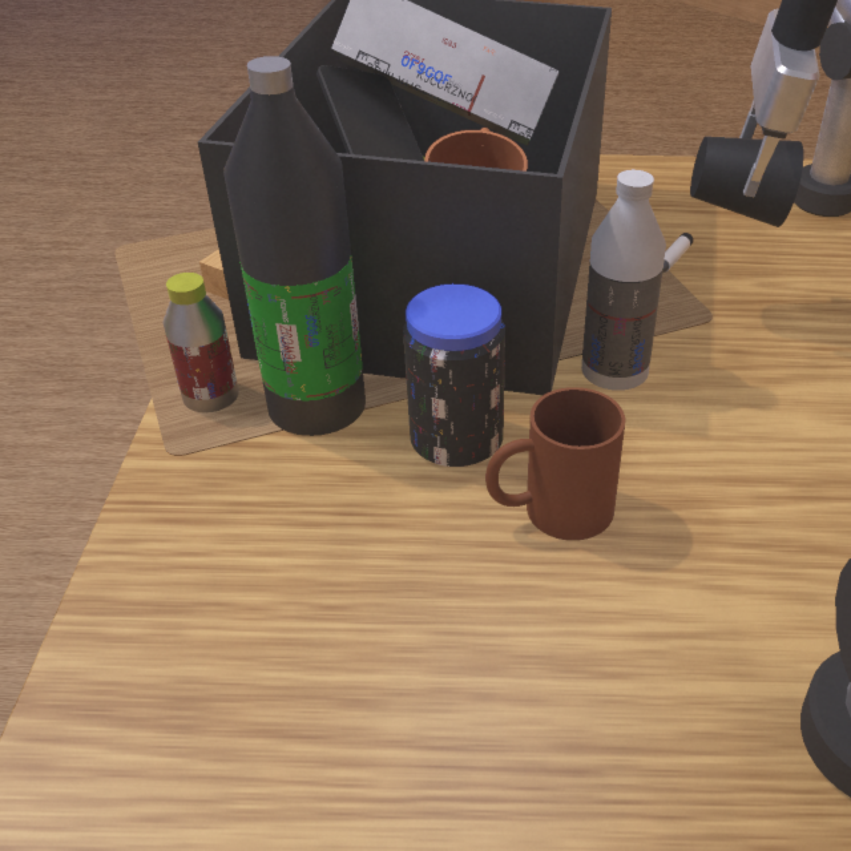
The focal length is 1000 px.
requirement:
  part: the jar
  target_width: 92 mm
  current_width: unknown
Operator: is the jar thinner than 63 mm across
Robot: No
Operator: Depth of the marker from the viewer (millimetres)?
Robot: 1094 mm
